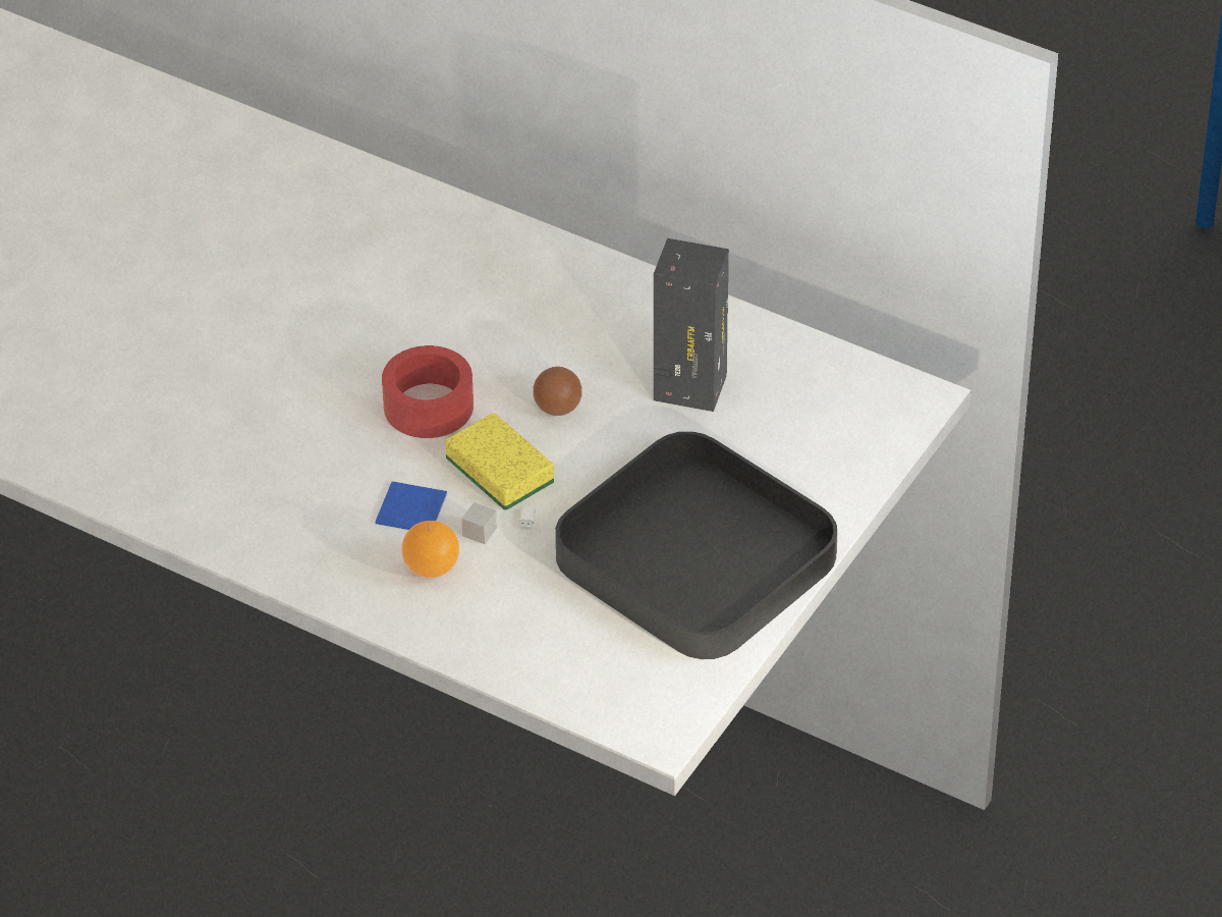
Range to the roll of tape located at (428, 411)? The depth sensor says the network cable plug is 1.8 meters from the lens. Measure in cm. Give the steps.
True span ~ 10.2 cm
Edges: (383, 391), (473, 391)
Apparent span = 473 - 383 = 90 px
Focal length ~ 4080 px
Distance from the camera = focal length * true span / apparent span = 4080 * 10.2 / 90 = 462.4 cm
